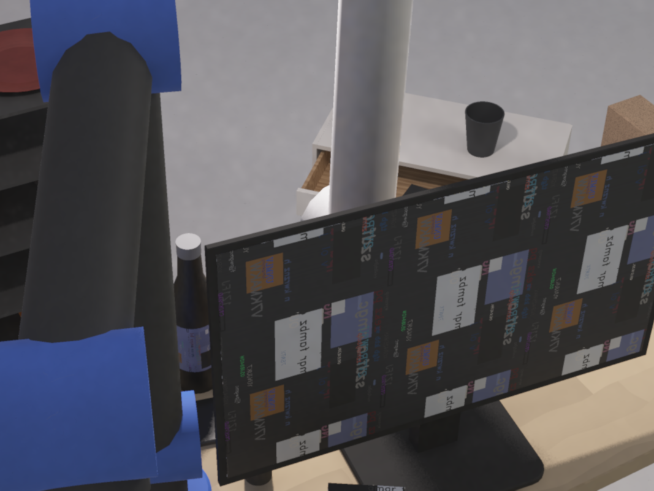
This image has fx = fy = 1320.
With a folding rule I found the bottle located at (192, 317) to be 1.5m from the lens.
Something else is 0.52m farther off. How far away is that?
2.02m
